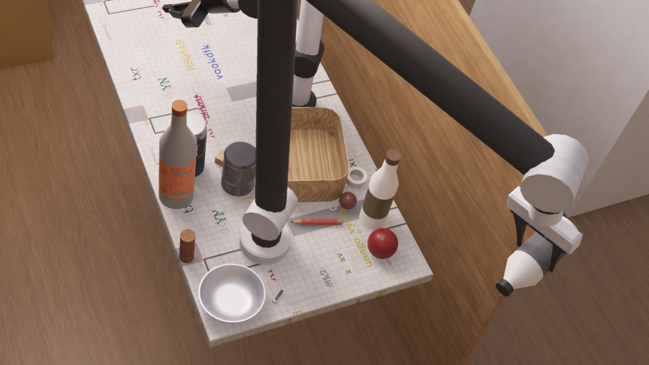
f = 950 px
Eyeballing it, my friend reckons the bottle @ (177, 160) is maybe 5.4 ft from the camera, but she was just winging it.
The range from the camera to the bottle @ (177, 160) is 6.3 ft.
